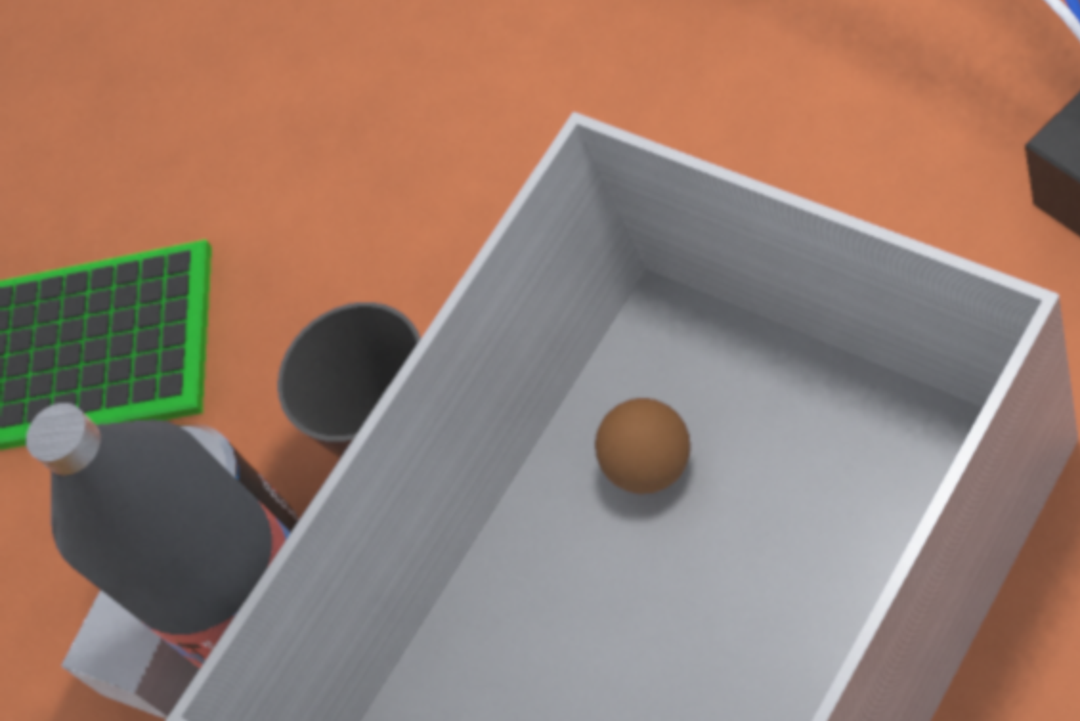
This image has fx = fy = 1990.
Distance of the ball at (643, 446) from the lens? 1147 mm
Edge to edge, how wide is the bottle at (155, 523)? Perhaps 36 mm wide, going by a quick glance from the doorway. 86 mm
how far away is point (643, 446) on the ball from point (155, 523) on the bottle 298 mm
